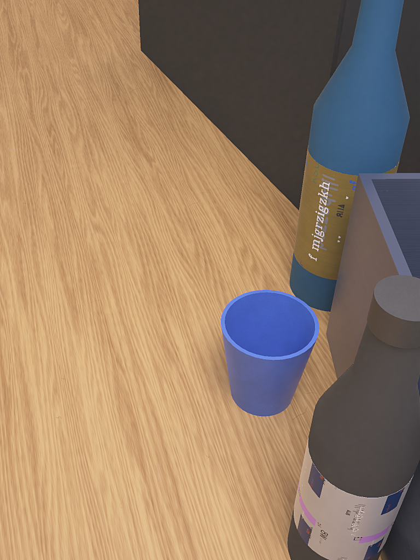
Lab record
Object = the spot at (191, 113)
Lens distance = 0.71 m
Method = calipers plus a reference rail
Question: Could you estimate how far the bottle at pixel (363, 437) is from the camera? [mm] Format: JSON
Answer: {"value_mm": 251}

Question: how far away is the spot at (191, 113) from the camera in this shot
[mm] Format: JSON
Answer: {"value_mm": 710}

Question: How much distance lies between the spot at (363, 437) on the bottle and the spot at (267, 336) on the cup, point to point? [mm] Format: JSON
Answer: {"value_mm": 172}

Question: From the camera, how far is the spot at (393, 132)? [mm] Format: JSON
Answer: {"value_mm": 386}

